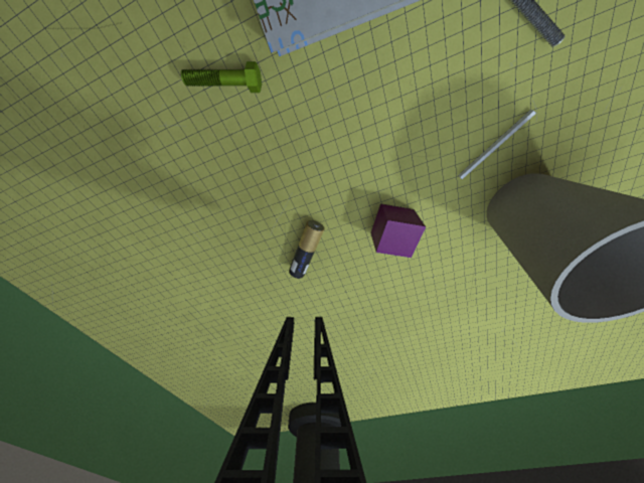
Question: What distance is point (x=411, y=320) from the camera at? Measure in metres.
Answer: 0.25 m

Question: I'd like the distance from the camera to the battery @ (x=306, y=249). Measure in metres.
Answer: 0.19 m

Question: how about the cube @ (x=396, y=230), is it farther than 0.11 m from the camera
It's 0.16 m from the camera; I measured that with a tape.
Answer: yep

